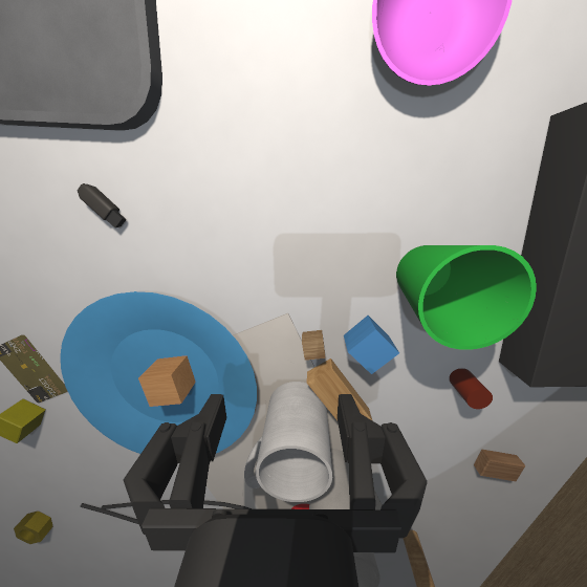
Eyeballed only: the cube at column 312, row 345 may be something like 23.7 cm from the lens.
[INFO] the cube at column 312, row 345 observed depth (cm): 25.9
